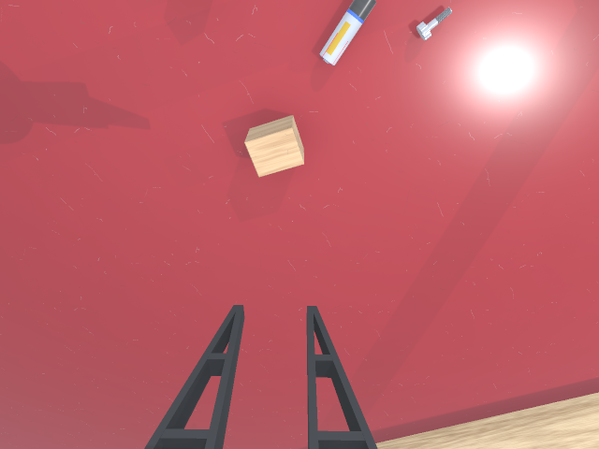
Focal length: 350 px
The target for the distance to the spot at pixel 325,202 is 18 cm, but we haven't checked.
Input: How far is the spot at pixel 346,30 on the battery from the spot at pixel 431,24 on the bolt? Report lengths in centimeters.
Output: 6.3 cm
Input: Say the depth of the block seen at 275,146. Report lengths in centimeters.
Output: 27.7 cm
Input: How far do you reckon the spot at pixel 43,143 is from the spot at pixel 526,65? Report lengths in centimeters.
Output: 41.2 cm
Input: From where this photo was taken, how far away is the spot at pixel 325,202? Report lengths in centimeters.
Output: 34.6 cm
